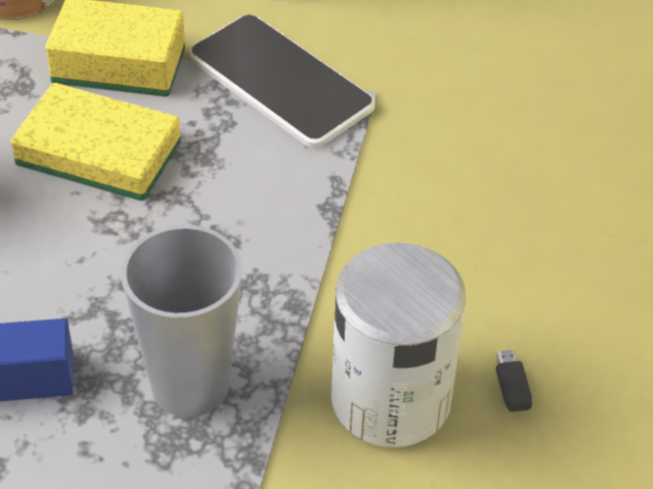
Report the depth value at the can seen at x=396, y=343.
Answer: Roughly 808 millimetres from the viewpoint.
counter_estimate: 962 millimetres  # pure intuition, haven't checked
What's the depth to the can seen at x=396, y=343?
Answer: 808 millimetres, roughly.
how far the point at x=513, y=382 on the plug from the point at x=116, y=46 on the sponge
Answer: My estimate is 383 millimetres.
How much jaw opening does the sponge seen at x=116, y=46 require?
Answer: 65 millimetres
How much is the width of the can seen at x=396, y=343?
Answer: Approximately 72 millimetres.
